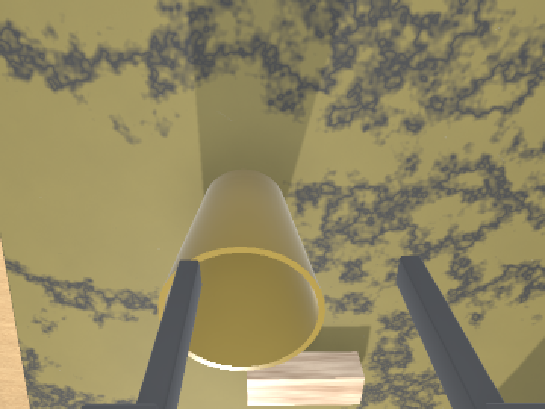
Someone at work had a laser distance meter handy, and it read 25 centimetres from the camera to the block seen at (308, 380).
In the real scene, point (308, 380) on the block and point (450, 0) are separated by 21 centimetres, point to point.
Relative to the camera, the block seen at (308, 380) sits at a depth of 25 centimetres.
